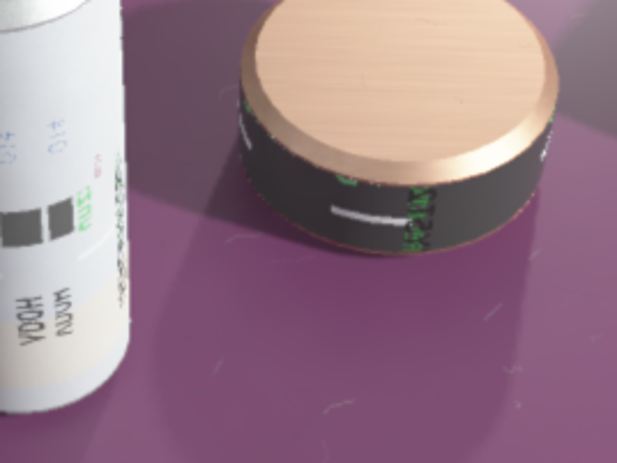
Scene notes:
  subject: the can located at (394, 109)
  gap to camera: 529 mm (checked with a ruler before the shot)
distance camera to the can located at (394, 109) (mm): 529
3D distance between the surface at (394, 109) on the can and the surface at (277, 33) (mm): 42
